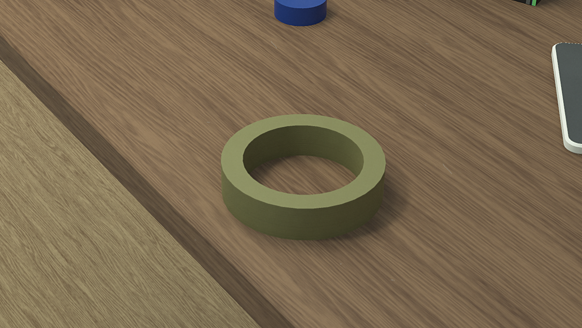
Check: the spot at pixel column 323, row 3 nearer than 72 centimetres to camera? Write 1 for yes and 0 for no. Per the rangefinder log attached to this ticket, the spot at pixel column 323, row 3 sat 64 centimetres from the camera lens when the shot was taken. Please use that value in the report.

1

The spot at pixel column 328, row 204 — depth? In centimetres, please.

47.6 centimetres

